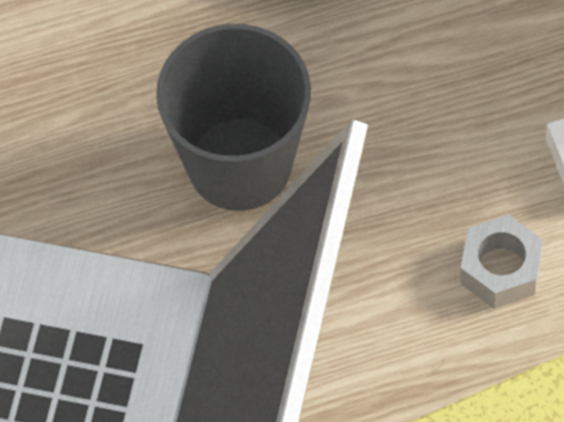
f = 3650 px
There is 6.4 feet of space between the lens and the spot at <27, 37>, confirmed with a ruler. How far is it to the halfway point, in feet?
3.2 feet
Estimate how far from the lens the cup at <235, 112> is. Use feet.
6.3 feet
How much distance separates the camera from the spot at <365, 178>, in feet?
6.3 feet
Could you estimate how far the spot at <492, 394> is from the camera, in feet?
5.9 feet
